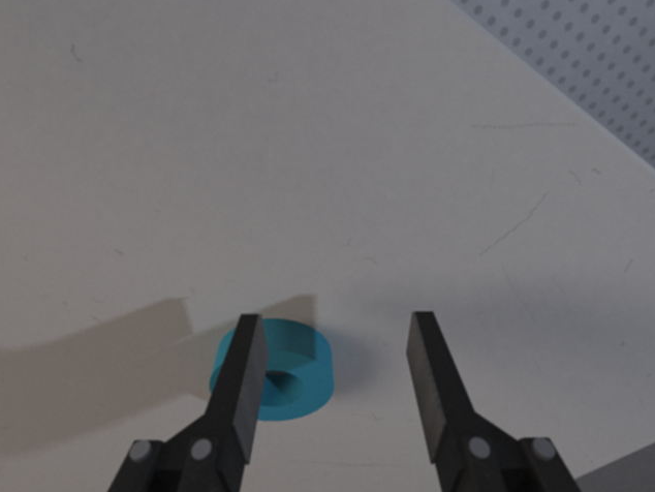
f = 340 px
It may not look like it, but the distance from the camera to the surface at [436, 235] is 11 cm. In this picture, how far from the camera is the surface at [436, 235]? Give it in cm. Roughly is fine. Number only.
11
